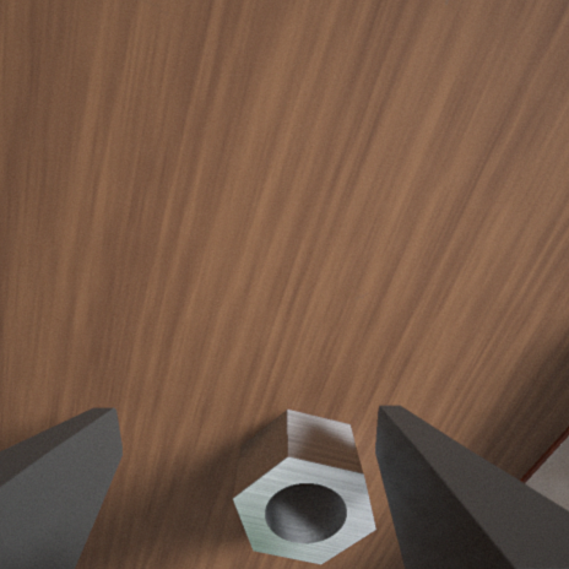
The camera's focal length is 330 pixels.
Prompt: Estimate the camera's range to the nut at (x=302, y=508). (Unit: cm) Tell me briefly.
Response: 11.3 cm from the camera.

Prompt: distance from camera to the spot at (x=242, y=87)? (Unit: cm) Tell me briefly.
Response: Looks like 8.3 cm.

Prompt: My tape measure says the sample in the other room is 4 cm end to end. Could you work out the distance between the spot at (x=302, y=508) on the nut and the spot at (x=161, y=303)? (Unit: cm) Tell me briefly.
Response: Looks like 8.4 cm.

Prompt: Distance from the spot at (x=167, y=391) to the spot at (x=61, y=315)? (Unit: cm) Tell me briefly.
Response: About 4 cm.

